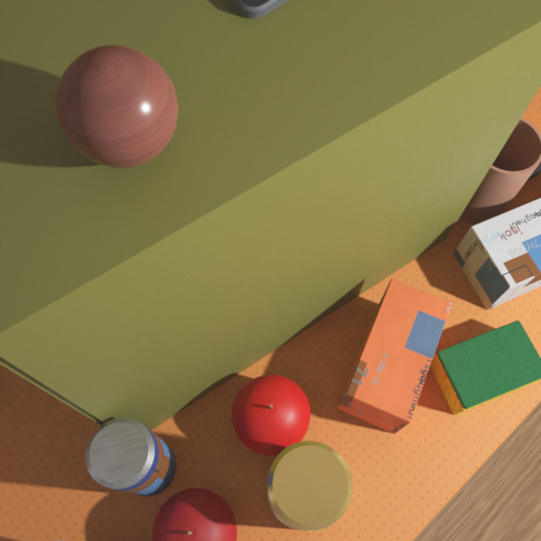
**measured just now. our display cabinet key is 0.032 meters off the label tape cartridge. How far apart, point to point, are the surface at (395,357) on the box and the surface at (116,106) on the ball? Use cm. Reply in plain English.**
They're about 37.7 cm apart.

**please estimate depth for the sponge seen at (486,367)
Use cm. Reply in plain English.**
Looks like 59.8 cm.

